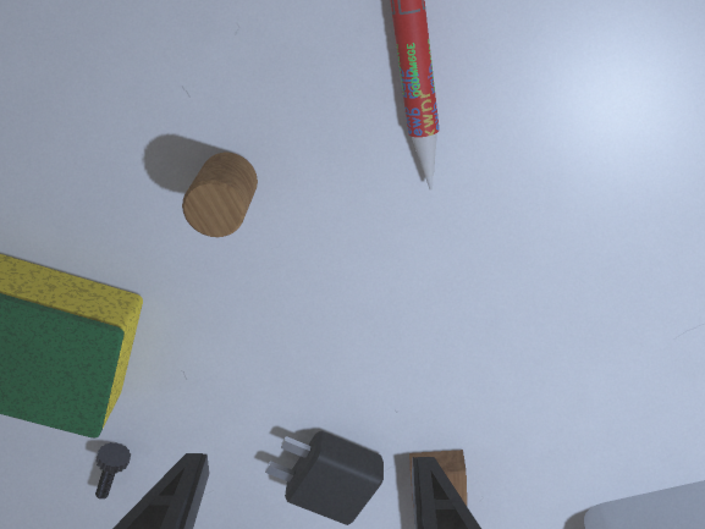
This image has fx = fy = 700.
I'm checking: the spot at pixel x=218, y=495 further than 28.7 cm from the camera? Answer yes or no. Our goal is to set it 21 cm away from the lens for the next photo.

Yes

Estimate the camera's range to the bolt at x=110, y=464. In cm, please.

Approx. 41.7 cm

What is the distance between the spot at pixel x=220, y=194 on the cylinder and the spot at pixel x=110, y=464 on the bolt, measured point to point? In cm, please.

Approx. 20.1 cm

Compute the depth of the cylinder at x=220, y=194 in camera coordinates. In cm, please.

Approx. 31 cm

